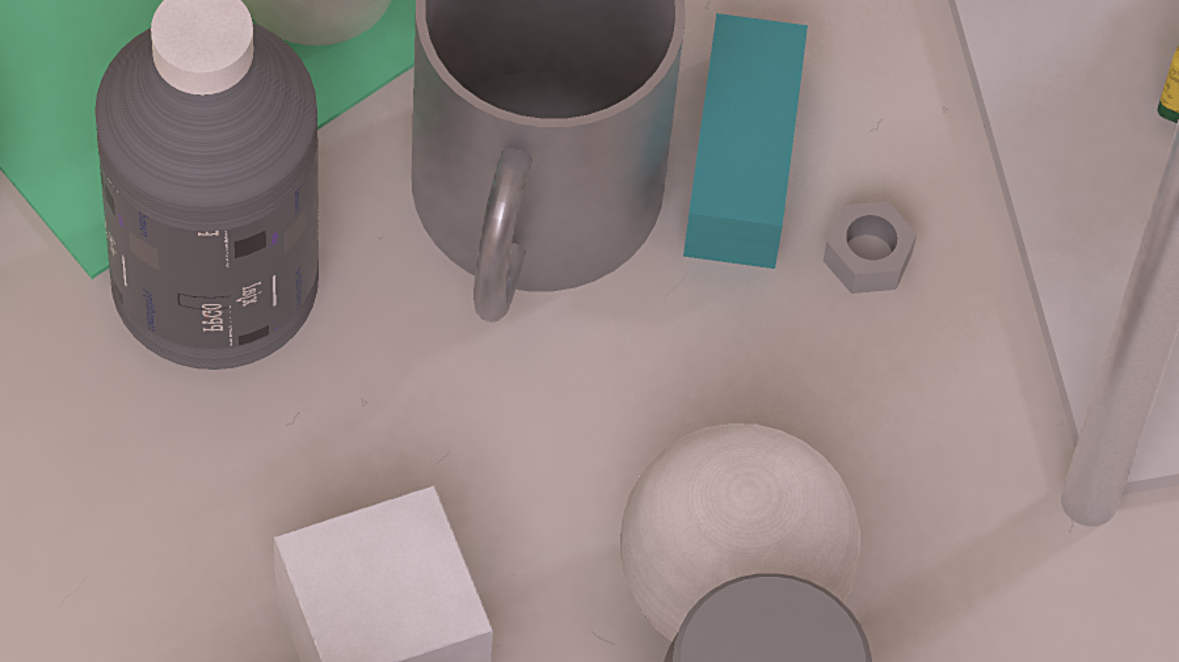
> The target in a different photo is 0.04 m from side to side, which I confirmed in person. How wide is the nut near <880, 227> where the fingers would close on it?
0.03 m
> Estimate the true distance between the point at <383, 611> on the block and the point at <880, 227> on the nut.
0.23 m
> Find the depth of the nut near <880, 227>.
1.54 m
